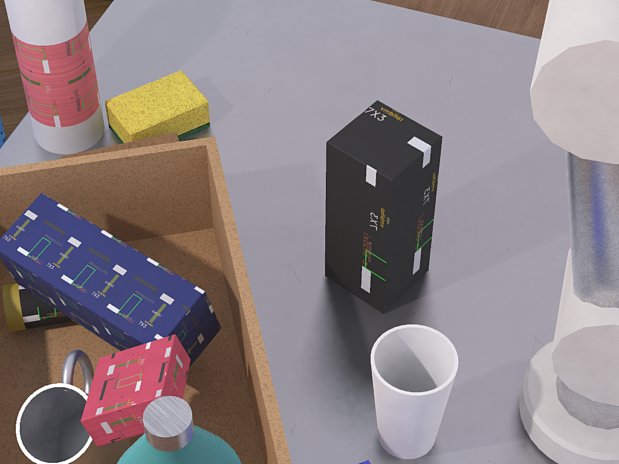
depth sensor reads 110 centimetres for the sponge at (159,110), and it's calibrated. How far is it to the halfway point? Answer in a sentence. That would be 55 centimetres.
